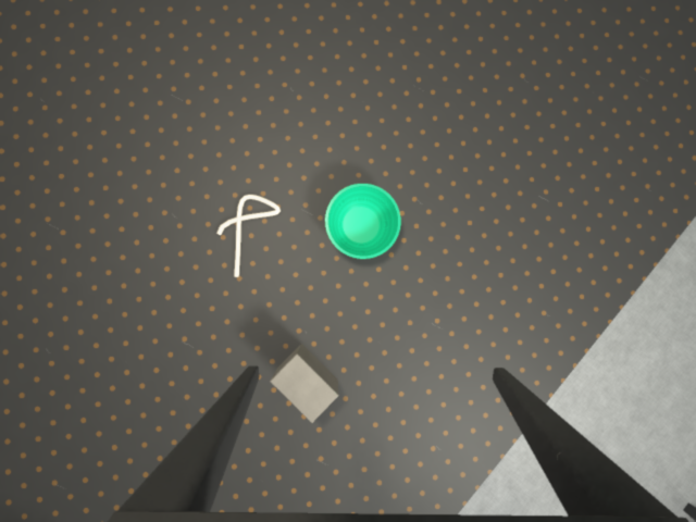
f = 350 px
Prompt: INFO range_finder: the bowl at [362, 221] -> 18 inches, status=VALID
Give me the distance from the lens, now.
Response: 18 inches.

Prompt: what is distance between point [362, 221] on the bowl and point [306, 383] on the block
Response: 8.2 inches.

